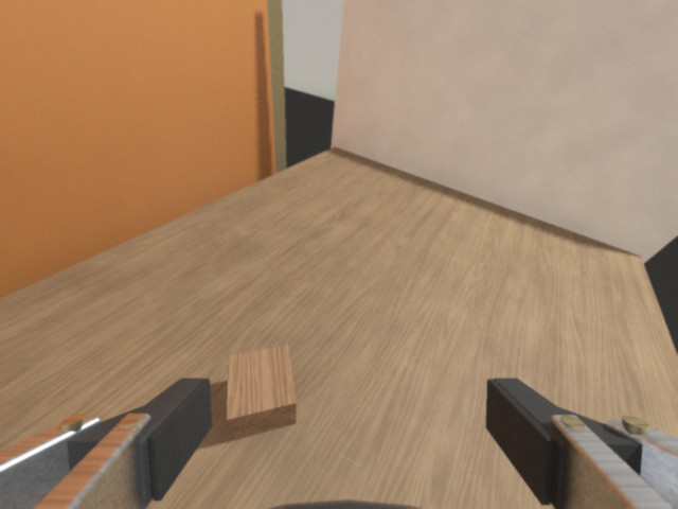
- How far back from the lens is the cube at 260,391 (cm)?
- 19.1 cm
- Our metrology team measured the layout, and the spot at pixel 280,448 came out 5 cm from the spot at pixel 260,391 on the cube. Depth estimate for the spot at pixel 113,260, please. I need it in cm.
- 30.3 cm
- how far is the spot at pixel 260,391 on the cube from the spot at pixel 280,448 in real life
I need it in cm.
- 5 cm
